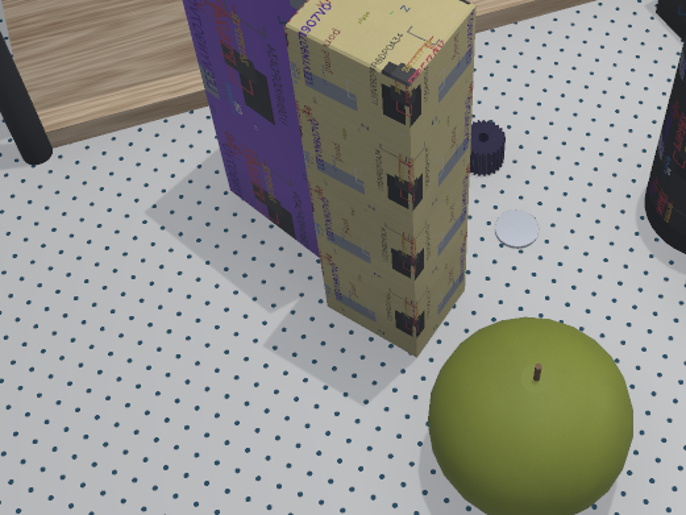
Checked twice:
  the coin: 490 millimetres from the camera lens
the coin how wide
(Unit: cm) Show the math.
Depth ≈ 49.0 cm, as given
Edge pixels: (495, 229), (537, 229)
Apparent span = 537 - 495 = 42 px
Focal length ≈ 1210 px
Physical span = depth · apparent span / focal length = 49.0 · 42 / 1210 = 1.7 cm
